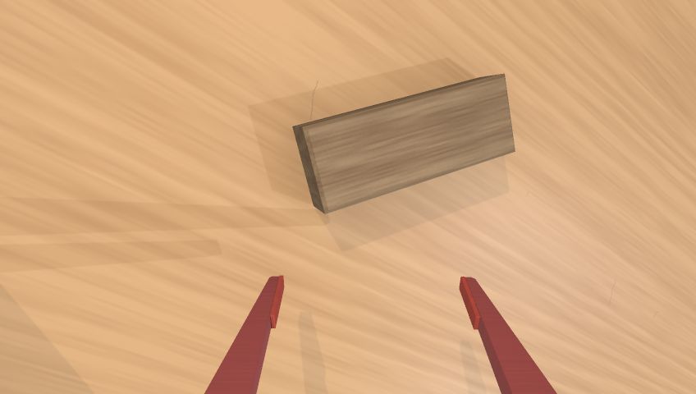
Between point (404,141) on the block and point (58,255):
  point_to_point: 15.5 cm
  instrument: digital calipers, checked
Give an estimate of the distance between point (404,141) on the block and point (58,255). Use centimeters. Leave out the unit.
15.5
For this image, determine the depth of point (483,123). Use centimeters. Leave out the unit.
20.8
